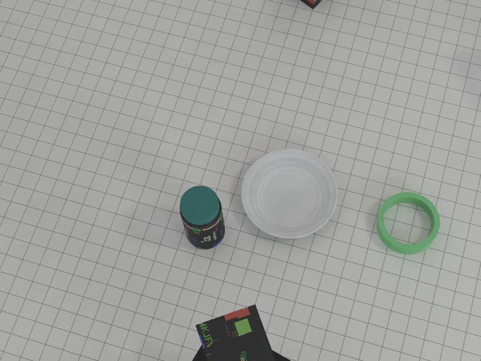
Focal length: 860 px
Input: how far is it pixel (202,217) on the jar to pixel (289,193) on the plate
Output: Close to 0.19 metres.
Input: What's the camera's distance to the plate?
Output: Roughly 1.34 metres.
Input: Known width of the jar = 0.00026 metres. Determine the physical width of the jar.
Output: About 0.06 metres, going by the photo. Is 0.00026 metres a typo?
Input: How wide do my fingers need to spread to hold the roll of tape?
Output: 0.09 metres wide.
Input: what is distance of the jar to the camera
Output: That's 1.2 metres.
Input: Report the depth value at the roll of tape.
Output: Maybe 1.31 metres.
